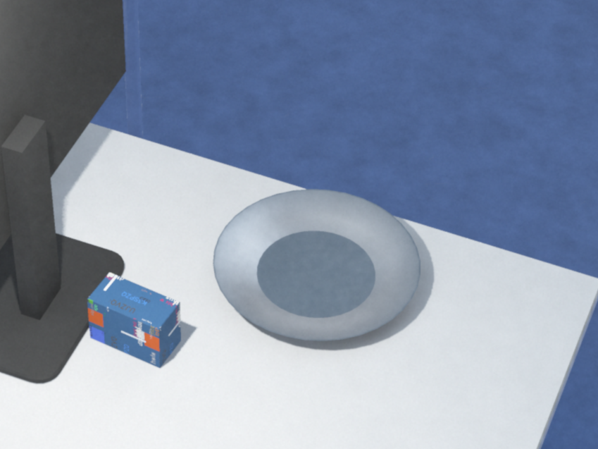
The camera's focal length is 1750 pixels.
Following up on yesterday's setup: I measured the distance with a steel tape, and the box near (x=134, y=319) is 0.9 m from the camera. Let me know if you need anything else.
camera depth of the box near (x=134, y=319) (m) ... 0.9
